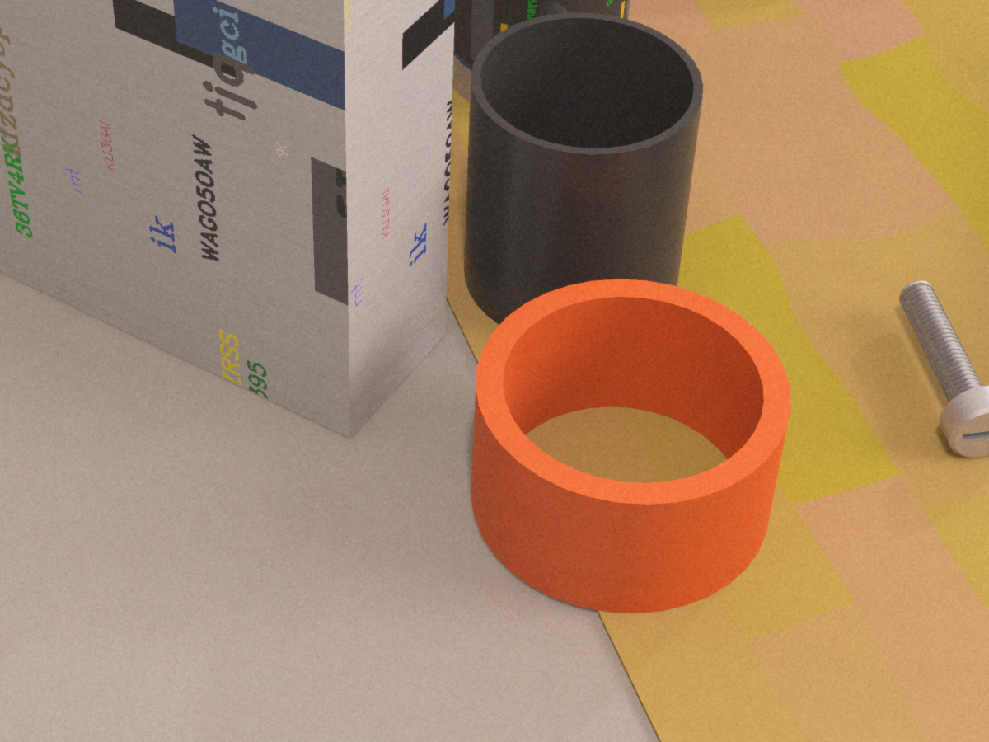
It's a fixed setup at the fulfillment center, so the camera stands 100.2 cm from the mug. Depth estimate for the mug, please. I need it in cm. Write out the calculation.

Distance ~ 100.2 cm (from the question)
So the depth is 100.2 cm.
